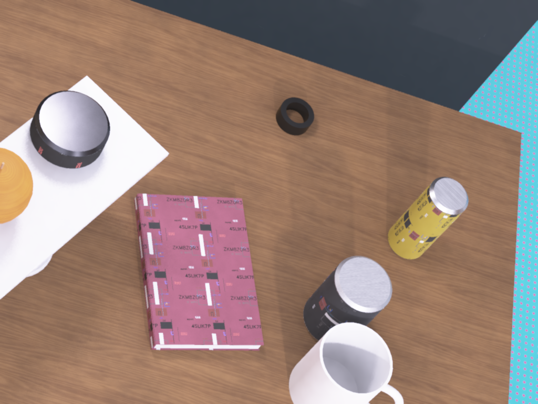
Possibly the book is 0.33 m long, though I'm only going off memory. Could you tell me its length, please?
approx. 0.2 m
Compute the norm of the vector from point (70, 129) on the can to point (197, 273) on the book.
approx. 0.27 m
